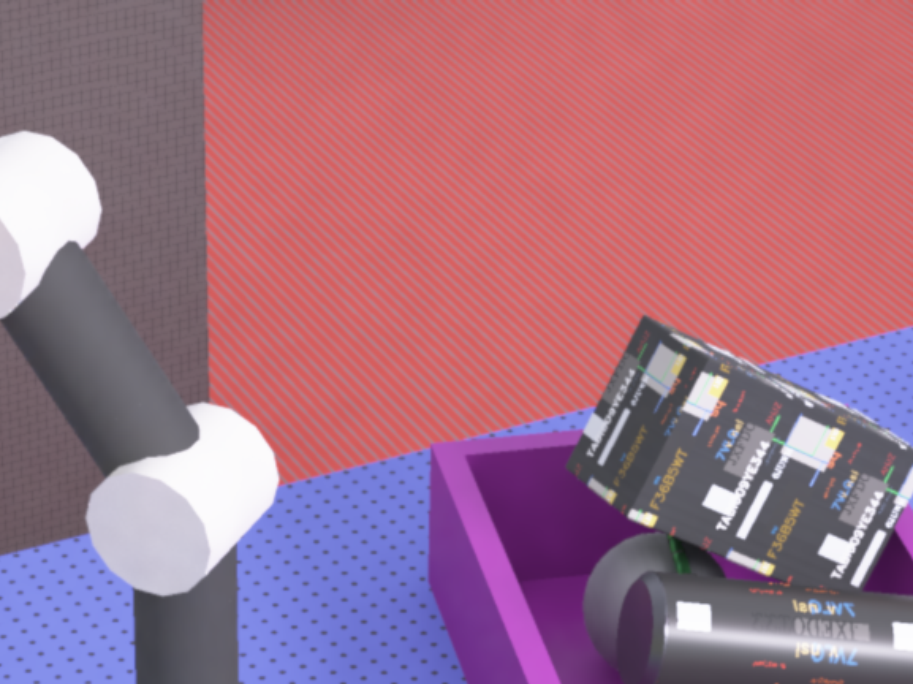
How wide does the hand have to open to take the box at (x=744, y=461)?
8 cm
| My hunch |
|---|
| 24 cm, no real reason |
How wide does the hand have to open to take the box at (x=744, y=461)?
8 cm
